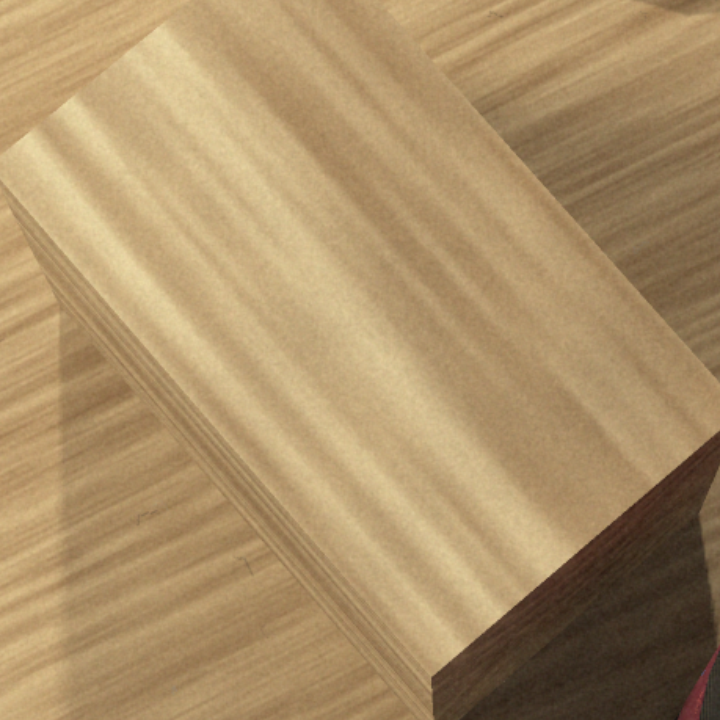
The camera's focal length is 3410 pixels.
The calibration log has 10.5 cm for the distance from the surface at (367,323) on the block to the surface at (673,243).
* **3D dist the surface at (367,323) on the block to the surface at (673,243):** 10.5 cm.
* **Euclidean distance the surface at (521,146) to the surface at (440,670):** 13.1 cm.
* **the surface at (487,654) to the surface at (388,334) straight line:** 5.2 cm.
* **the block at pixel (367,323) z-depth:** 47.2 cm.
